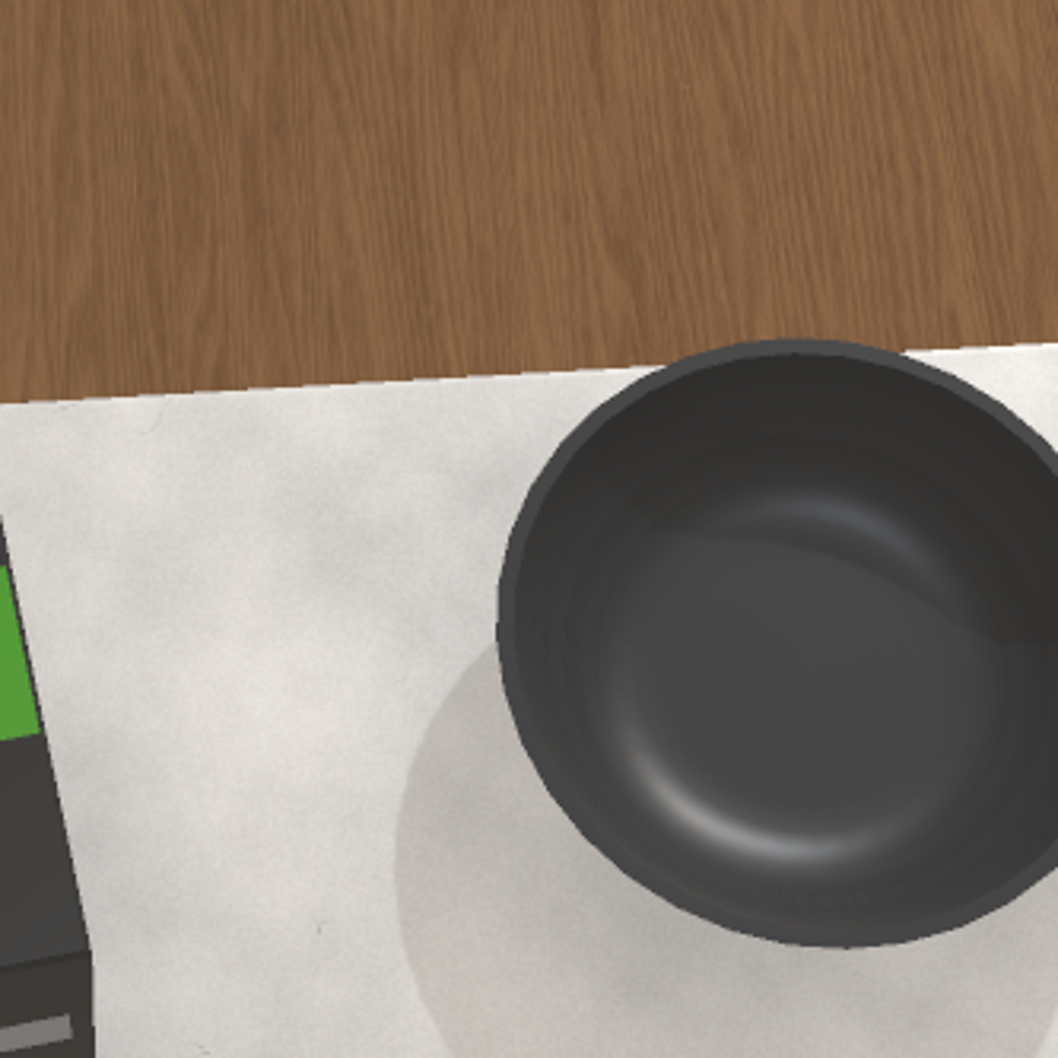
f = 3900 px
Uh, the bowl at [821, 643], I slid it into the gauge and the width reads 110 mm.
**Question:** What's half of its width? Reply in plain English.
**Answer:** It works out to 55 mm.

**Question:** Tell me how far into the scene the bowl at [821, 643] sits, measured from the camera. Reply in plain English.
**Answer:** The camera sees the bowl at [821, 643] at a depth of 687 mm.

